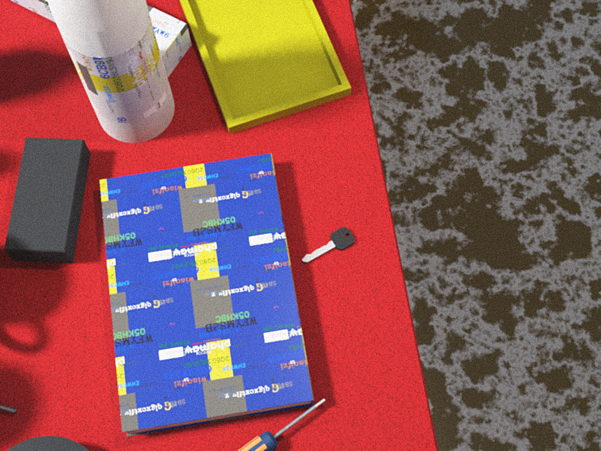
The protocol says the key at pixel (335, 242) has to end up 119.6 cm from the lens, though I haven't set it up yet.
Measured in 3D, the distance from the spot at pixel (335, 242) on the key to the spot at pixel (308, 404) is 15.2 cm.
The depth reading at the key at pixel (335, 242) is 88 cm.
